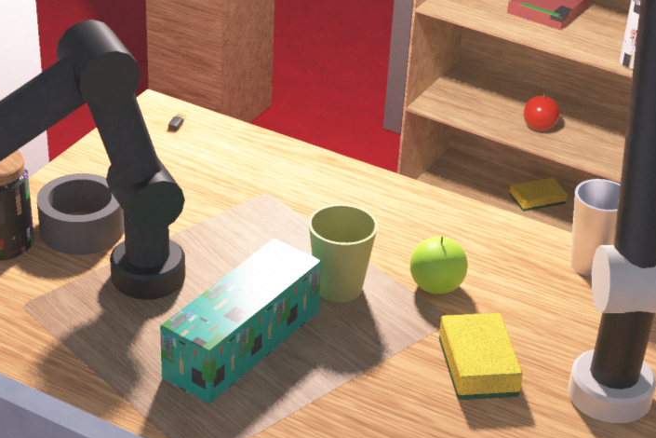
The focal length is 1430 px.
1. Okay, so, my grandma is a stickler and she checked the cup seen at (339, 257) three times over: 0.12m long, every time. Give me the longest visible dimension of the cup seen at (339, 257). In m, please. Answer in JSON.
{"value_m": 0.12}
